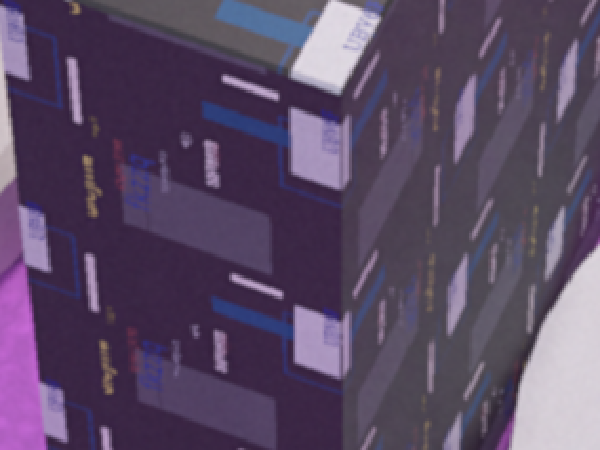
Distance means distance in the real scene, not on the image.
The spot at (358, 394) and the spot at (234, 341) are 25 millimetres apart.
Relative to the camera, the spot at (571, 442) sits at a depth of 830 millimetres.
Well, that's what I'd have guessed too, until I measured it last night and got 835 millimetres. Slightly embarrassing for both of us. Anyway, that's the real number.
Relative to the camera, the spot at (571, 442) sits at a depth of 835 millimetres.
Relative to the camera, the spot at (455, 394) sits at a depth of 791 millimetres.
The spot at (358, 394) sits 712 millimetres from the camera.
